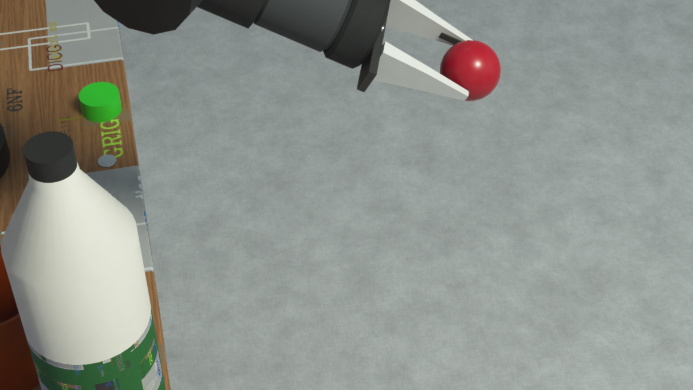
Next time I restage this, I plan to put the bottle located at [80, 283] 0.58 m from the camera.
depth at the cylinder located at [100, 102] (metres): 1.2
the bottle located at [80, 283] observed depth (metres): 0.73
